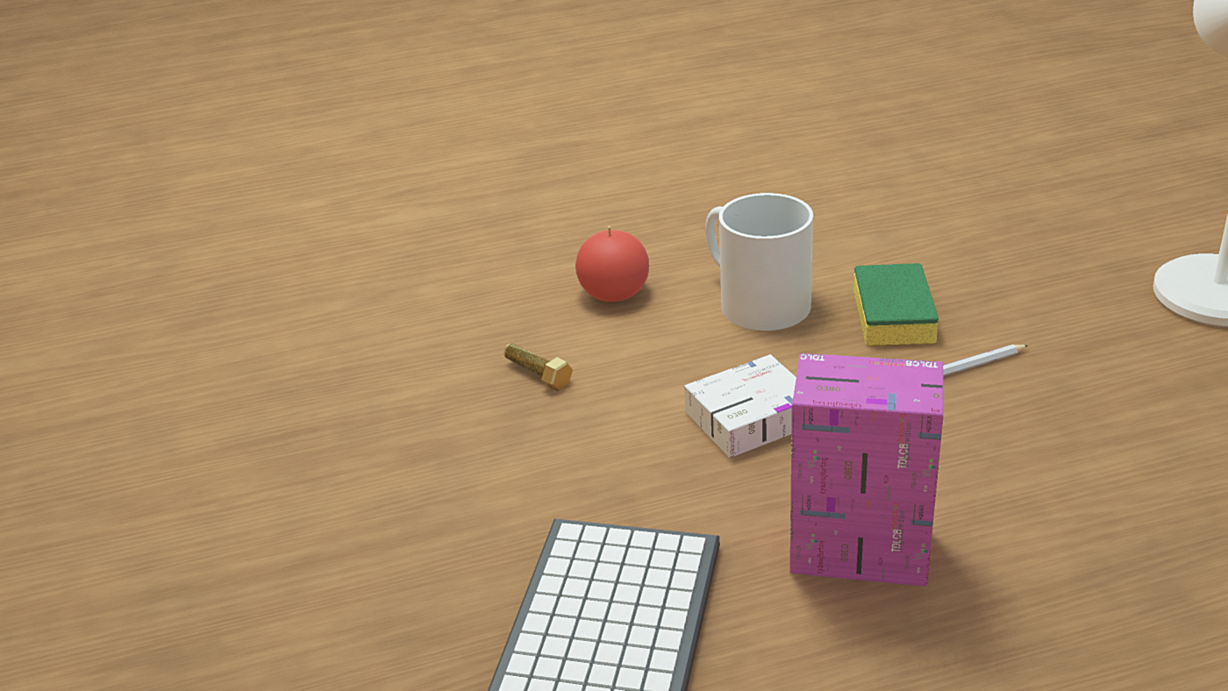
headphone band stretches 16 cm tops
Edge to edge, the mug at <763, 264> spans 9 cm.
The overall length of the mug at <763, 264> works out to 13.3 cm.
